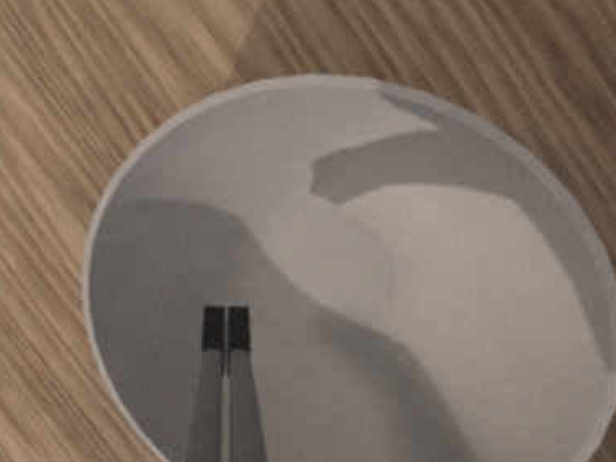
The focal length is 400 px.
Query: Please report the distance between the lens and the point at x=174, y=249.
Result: 6.9 inches
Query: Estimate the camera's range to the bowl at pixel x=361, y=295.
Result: 7.4 inches
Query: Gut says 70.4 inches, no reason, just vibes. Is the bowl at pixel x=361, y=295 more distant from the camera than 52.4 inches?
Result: no
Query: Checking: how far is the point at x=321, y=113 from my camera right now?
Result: 5.5 inches
